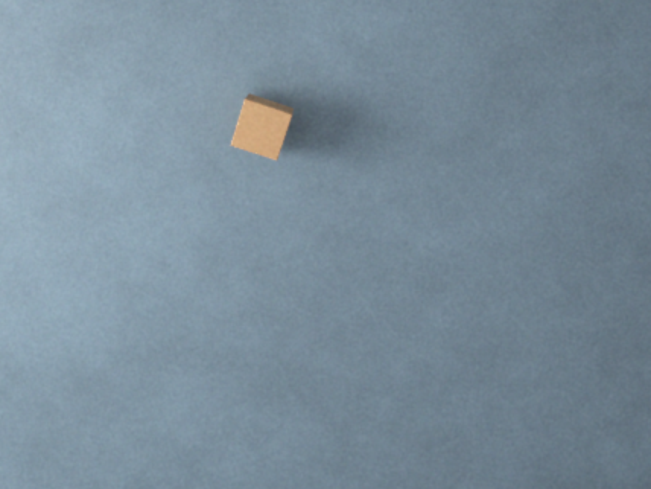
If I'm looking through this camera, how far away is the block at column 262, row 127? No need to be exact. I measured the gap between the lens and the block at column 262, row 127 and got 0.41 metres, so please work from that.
The camera sees the block at column 262, row 127 at a depth of 0.41 metres.
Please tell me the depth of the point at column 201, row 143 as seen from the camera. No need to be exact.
Measured from the camera, the point at column 201, row 143 is 0.45 metres away.
